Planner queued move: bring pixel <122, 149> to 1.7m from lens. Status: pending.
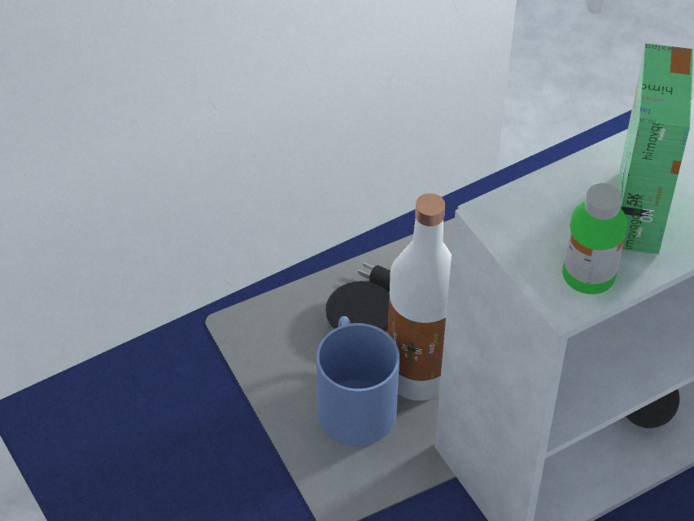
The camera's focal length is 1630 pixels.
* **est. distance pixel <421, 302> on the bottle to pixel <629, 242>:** 0.3m.
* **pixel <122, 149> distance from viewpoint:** 2.1m.
